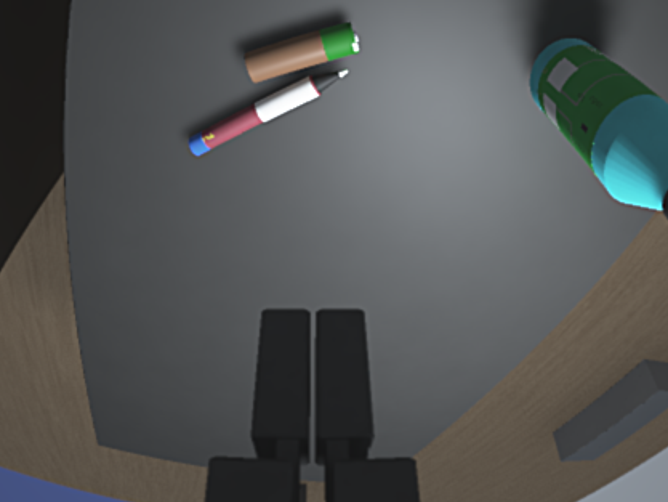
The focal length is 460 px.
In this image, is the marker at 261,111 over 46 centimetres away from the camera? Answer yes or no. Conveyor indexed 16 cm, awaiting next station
No
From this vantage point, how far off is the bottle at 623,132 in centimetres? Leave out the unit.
20.5
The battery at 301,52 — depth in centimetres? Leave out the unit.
26.6
